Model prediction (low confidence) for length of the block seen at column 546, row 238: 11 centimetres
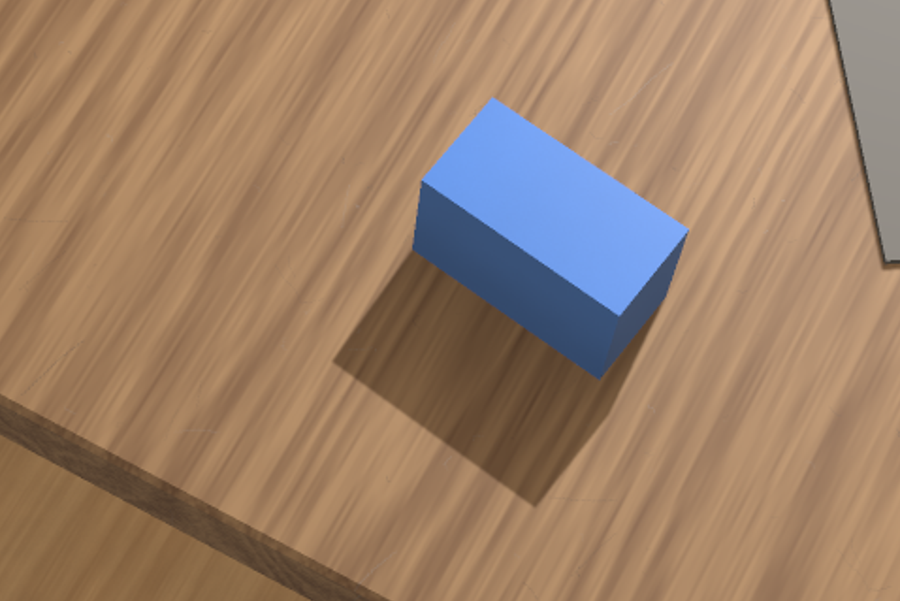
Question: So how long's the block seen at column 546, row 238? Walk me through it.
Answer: Distance from the camera ≈ 72.0 cm
Edges: (437, 161), (652, 310)
Apparent span = √((652 - 437)² + (310 - 161)²) = 262 px
Focal length ≈ 2650 px
Actual span = distance from the camera · apparent span / focal length = 72.0 · 262 / 2650 = 7.1 cm
